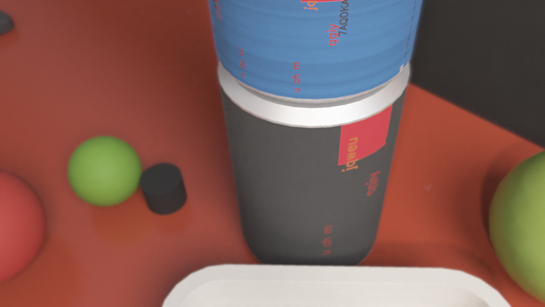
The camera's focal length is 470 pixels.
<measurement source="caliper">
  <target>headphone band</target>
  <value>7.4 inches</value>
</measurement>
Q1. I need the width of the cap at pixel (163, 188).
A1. 0.9 inches

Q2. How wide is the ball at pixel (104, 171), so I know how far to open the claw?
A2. 1.5 inches

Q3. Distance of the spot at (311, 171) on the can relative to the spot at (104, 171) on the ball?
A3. 5 inches

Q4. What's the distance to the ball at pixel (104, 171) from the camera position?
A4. 9.7 inches

